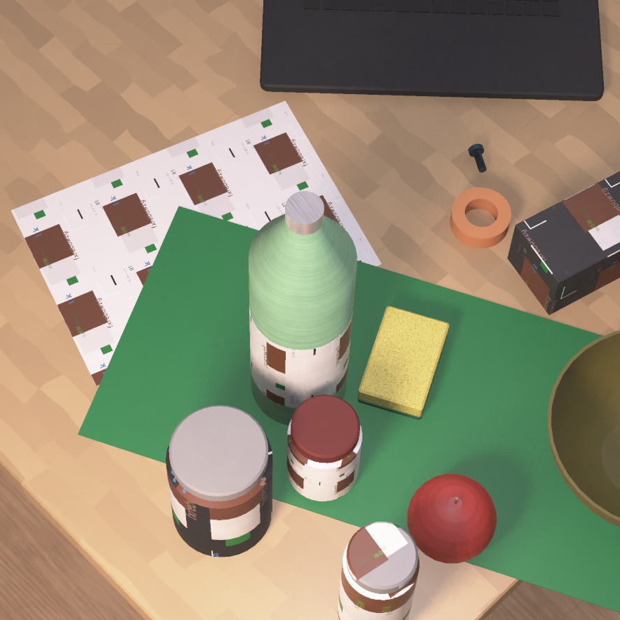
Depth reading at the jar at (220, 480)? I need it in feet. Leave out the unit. 5
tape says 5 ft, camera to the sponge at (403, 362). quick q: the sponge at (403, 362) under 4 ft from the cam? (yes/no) No
